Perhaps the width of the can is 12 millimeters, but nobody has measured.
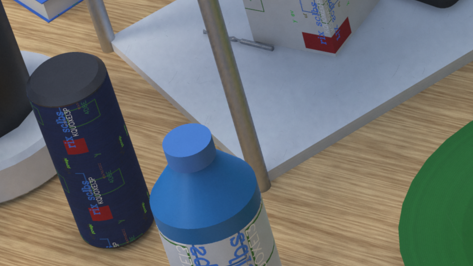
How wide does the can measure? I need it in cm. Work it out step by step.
Depth ≈ 122.4 cm
Edge pixels: (53, 164), (129, 136)
Size in the image = √((129 − 53)² + (164 − 136)²) = 81 px
Focal length ≈ 1890 px
True size = depth × size in the image / focal length = 122.4 × 81 / 1890 = 5.2 cm
